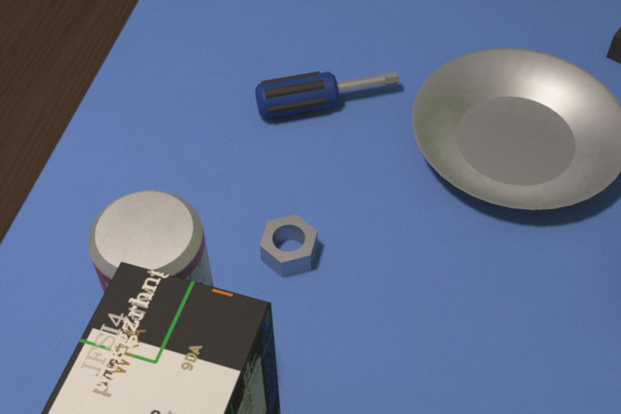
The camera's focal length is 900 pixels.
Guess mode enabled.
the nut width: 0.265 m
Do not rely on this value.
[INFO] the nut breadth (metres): 0.036
